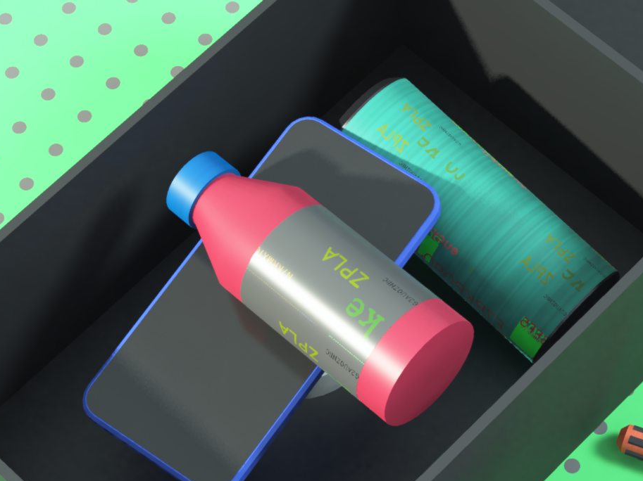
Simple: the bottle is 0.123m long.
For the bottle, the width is 0.044m.
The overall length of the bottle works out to 0.123m.
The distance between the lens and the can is 0.898m.
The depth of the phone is 0.879m.
